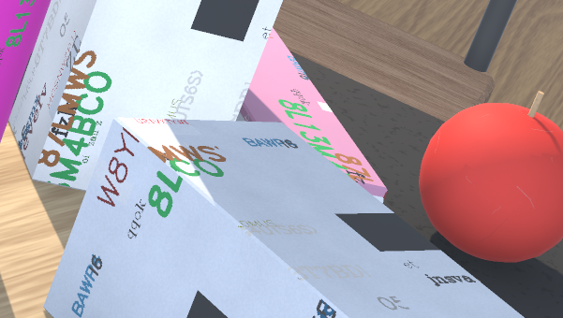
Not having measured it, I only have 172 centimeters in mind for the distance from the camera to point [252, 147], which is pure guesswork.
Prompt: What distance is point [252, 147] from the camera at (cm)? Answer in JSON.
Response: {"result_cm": 74.2}

